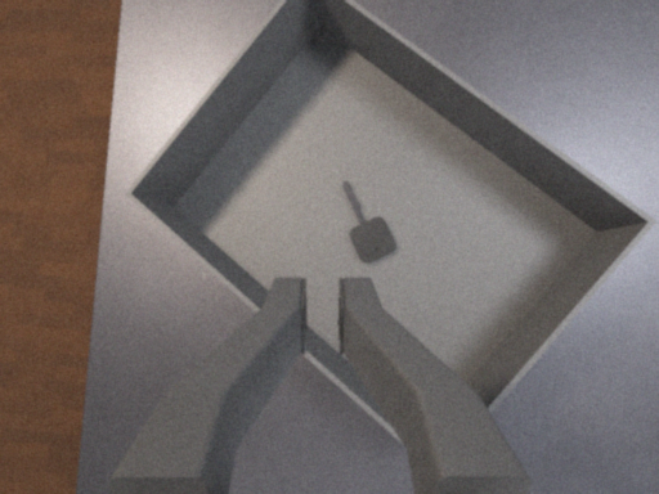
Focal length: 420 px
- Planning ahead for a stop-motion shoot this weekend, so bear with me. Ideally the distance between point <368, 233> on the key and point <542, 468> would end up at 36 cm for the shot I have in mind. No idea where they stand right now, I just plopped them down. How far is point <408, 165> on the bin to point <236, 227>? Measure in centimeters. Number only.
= 13.5
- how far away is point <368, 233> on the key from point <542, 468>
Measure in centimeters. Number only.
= 19.6
